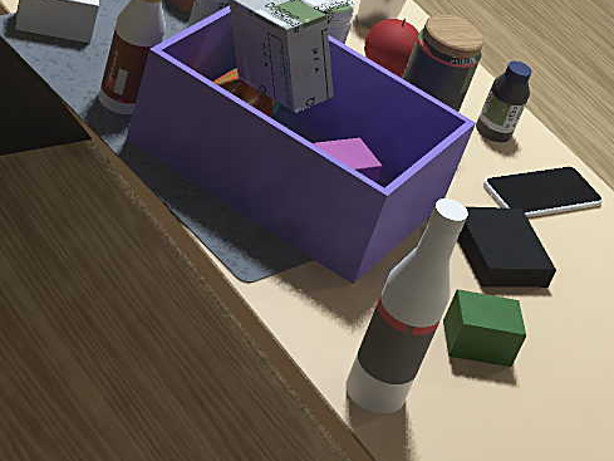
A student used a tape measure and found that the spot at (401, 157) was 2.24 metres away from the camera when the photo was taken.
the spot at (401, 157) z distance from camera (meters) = 2.24
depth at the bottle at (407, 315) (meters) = 1.81
